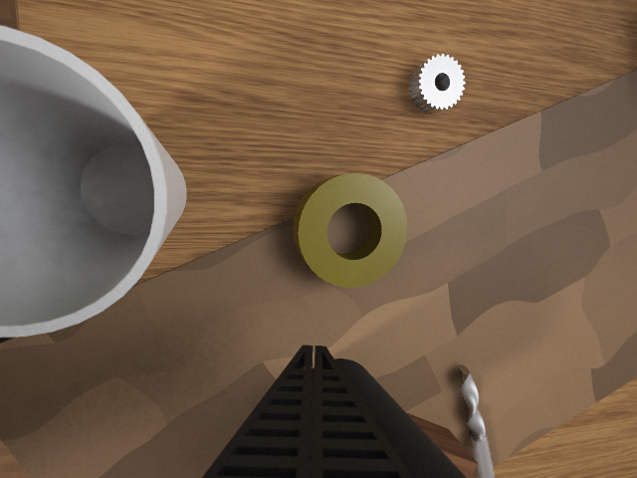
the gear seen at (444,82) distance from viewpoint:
19 cm
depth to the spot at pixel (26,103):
10 cm
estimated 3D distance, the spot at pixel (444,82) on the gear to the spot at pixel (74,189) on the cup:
21 cm
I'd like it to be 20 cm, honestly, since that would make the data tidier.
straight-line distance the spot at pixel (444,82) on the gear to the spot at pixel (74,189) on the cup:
21 cm
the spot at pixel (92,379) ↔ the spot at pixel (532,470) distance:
34 cm
